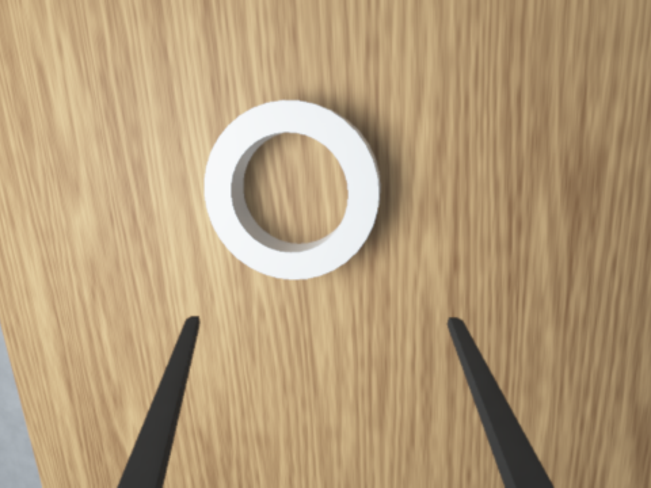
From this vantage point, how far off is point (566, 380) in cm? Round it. About 30 centimetres from the camera.
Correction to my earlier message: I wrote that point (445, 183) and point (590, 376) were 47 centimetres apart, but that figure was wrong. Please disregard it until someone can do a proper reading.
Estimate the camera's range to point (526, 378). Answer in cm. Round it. 30 centimetres from the camera.
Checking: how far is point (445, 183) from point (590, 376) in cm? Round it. It comes to 16 centimetres.
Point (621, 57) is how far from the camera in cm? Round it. I'd say 25 centimetres.
